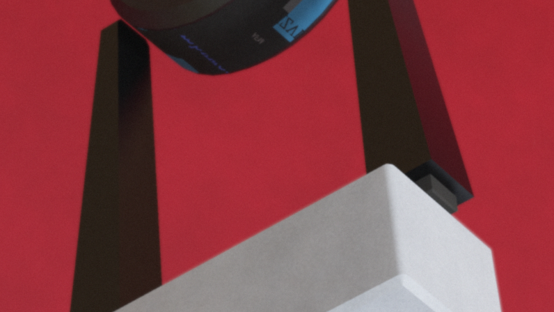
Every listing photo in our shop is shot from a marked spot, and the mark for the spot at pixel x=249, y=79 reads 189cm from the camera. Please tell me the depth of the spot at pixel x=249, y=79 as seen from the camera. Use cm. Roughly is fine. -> The depth is 189cm.
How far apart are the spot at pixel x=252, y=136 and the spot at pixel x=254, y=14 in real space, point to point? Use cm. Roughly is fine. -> I get 101cm.
